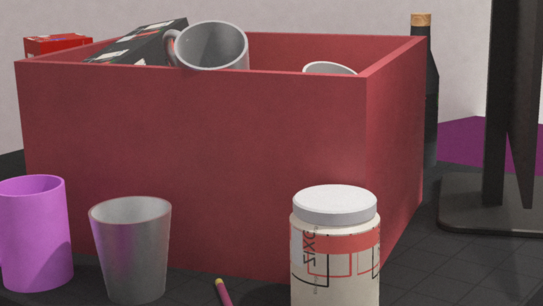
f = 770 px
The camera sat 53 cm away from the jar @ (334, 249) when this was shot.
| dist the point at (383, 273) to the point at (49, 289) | 27.6 cm. |
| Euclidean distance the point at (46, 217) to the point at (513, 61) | 44.5 cm. |
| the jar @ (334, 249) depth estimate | 53 cm. |
